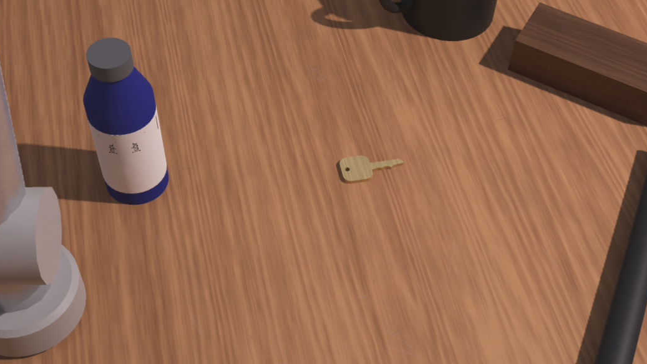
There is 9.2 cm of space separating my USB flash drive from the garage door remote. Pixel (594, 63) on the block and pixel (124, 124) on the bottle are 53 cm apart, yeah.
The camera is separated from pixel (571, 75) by 104.3 cm.
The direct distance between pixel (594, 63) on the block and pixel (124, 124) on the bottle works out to 53 cm.
